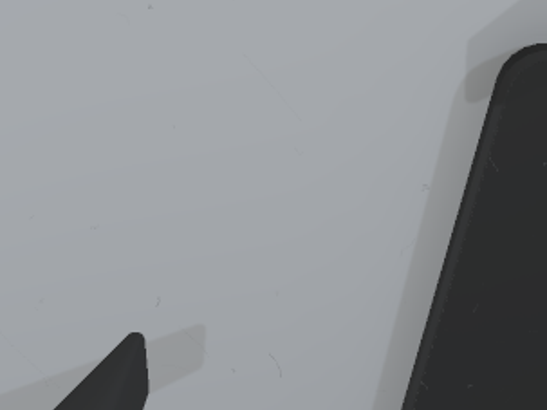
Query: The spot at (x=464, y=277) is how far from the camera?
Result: 21 centimetres
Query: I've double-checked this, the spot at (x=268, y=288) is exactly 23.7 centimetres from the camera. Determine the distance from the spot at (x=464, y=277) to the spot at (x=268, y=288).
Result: 5.8 centimetres
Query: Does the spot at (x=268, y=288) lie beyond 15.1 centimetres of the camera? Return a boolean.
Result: true
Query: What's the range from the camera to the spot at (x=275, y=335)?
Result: 24.6 centimetres
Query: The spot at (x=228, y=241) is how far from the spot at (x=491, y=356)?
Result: 8.6 centimetres
